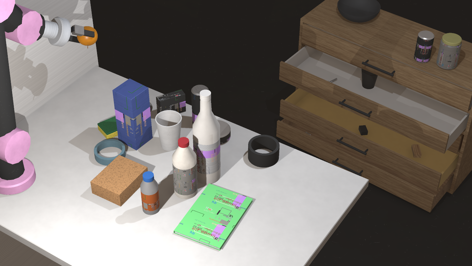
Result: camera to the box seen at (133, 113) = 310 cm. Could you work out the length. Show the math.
Depth: about 310.0 cm (as stated)
Opposite edges: (129, 78), (137, 149)
Size in pixels = sqrt((137 - 129)^2 + (149 - 78)^2) = 71 px
Focal length: about 780 px
Actual size = depth * size in pixels / focal length = 310.0 * 71 / 780 = 28.2 cm
